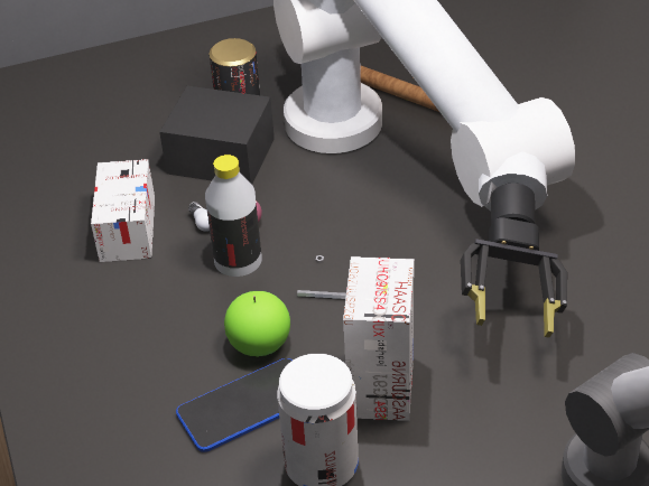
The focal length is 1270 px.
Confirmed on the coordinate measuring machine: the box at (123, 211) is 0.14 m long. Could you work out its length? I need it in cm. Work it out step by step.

Physical span ~ 14.0 cm (from the question)
No estimate is needed, so the answer is 14.0 cm.
